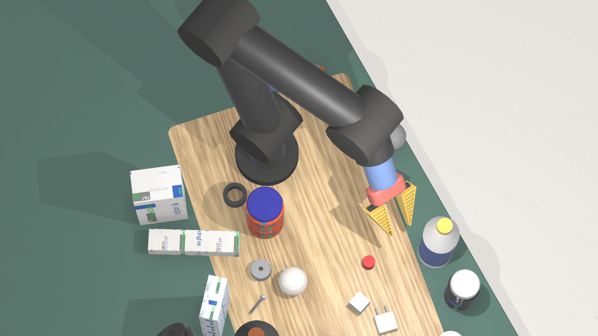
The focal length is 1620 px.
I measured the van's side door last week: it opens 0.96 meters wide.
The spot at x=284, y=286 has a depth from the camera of 3.19 meters.
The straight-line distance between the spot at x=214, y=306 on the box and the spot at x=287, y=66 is 0.51 meters.
